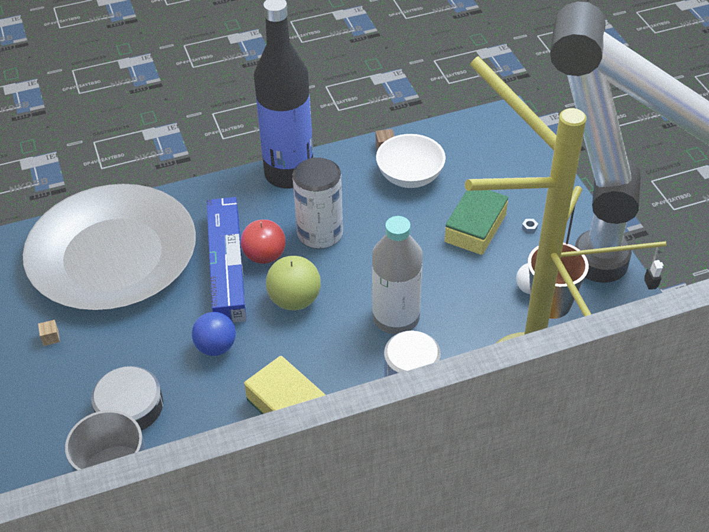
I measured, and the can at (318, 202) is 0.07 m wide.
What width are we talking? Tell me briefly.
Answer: That's given as 0.07 m.
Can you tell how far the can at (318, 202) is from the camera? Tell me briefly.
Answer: 1.59 m from the camera.
